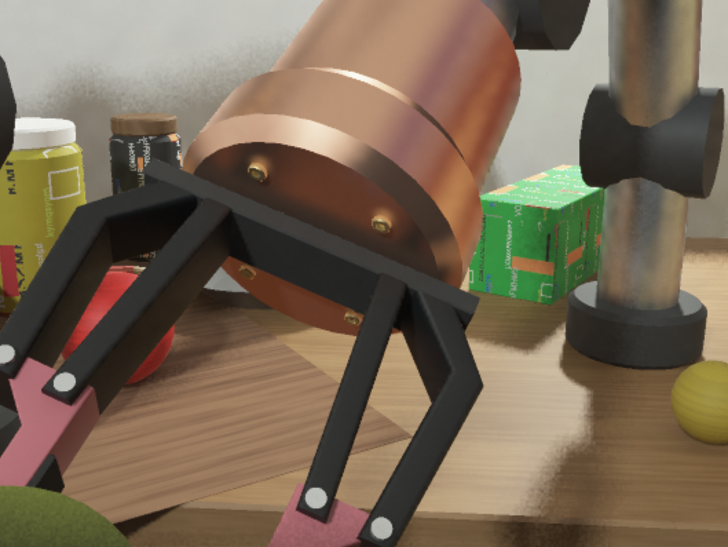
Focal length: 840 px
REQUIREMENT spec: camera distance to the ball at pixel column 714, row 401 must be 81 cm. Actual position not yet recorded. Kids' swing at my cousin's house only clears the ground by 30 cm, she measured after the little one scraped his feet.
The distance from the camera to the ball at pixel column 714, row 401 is 41.9 cm.
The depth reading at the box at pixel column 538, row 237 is 64.4 cm.
